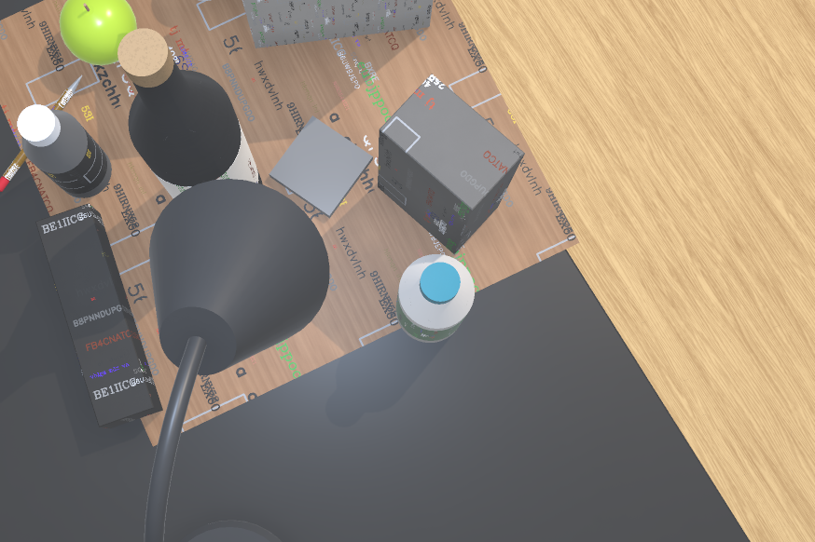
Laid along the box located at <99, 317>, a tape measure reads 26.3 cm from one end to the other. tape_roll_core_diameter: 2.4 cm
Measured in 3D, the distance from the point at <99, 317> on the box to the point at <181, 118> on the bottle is 33.7 cm.
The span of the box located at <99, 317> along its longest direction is 26.3 cm.
